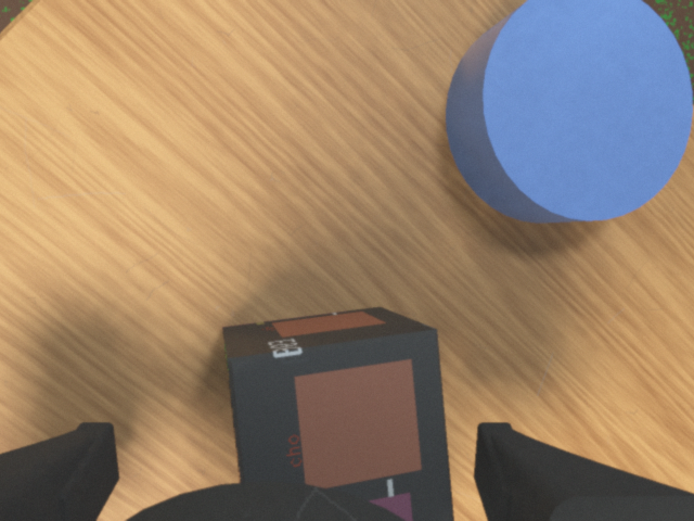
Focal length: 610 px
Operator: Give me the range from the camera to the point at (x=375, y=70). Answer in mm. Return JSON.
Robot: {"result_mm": 163}
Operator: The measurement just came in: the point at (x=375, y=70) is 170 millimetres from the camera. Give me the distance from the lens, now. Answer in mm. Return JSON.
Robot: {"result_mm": 170}
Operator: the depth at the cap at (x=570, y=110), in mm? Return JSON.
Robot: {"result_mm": 156}
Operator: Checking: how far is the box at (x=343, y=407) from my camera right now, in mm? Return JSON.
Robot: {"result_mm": 124}
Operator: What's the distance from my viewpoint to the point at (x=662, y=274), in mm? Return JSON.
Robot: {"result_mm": 192}
